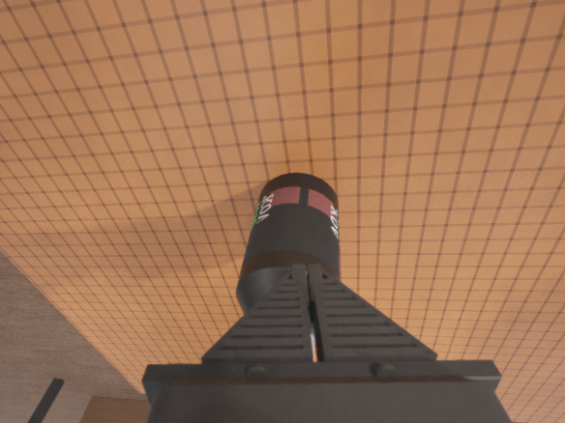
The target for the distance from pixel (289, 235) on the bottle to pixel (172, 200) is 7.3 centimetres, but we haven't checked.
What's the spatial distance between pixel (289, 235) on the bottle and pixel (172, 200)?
It comes to 10.9 centimetres.
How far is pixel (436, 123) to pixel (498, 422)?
The distance is about 14.8 centimetres.
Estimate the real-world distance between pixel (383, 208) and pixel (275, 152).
Roughly 8.1 centimetres in a straight line.
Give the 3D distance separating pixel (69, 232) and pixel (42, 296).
I get 210.1 centimetres.
